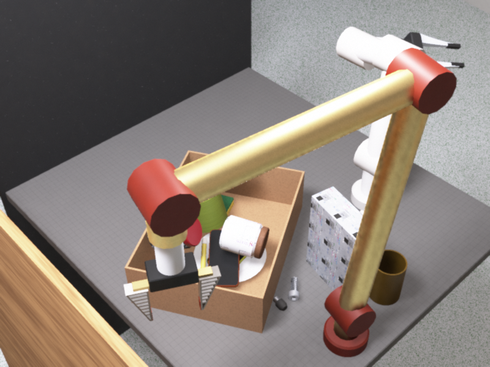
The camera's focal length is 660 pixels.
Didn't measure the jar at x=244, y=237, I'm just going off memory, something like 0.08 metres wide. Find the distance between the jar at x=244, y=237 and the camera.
Roughly 1.46 metres.
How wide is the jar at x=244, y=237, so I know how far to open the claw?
Roughly 0.1 metres.
